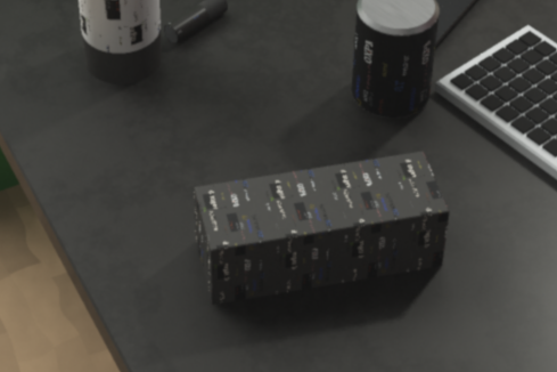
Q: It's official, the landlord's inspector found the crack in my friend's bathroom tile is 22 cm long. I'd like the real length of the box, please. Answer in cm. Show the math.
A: Distance from the camera ≈ 118.4 cm
Opposite edges: (197, 246), (445, 205)
Size in the image = √((445 − 197)² + (246 − 205)²) = 251 px
Focal length ≈ 1460 px
True size = distance from the camera × size in the image / focal length = 118.4 × 251 / 1460 = 20.4 cm
